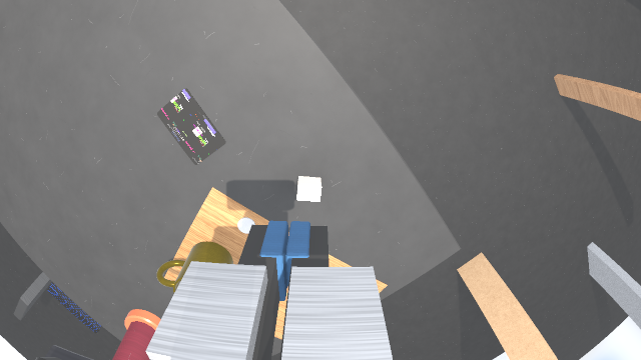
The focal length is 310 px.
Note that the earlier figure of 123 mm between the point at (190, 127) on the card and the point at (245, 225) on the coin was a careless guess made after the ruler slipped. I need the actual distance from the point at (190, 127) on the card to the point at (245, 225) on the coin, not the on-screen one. About 151 mm, straight-line.
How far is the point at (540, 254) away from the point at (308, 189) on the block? Around 2059 mm.
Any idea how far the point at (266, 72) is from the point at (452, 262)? 1657 mm or so.
